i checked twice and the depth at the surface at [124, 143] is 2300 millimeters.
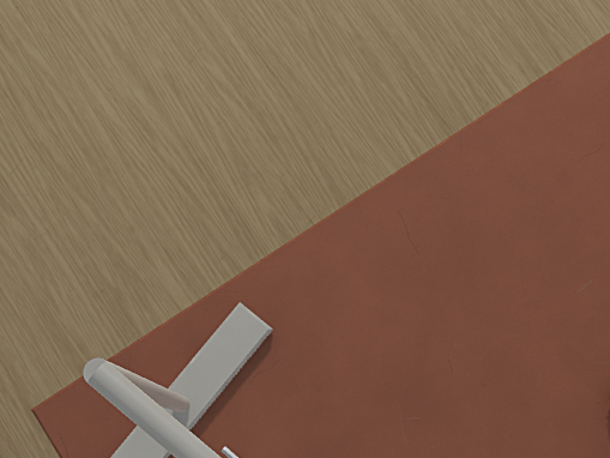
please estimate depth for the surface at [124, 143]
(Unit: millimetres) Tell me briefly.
The answer is 2300 millimeters.
